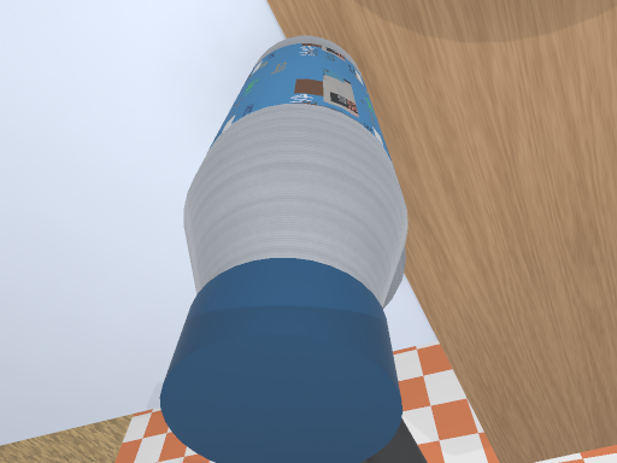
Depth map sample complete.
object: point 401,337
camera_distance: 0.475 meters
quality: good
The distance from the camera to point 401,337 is 0.475 meters.
